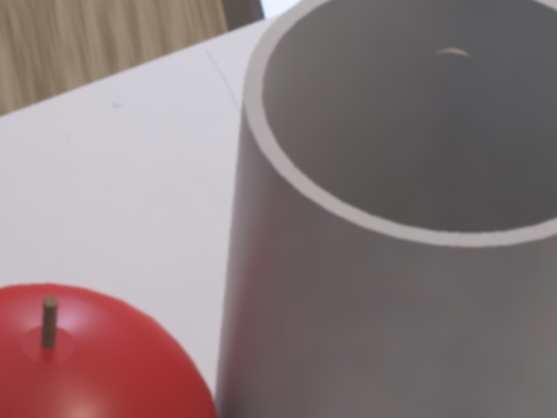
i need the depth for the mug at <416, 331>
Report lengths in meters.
0.733 meters.

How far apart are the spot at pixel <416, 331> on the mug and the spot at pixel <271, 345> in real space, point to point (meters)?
0.031 meters.

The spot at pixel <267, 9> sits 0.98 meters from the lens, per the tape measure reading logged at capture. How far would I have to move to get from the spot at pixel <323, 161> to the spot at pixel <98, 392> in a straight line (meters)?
0.07 meters.

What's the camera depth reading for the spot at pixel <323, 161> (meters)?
0.844 meters.

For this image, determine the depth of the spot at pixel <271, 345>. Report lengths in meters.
0.806 meters.

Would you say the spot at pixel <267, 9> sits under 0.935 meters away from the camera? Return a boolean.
False

